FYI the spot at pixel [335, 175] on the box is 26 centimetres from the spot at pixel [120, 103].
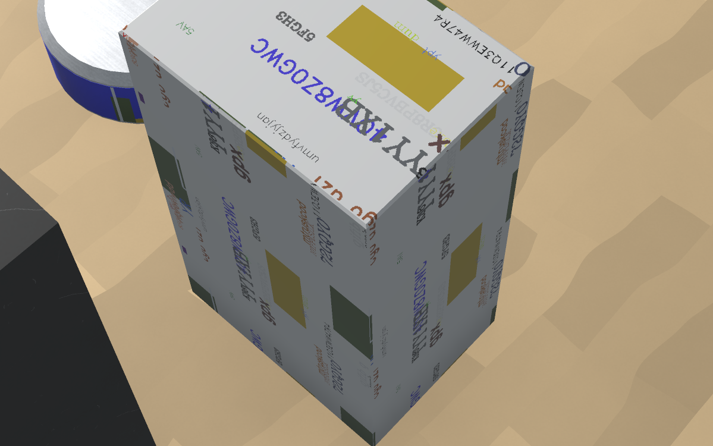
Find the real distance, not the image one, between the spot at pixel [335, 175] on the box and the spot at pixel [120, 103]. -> 26 centimetres.
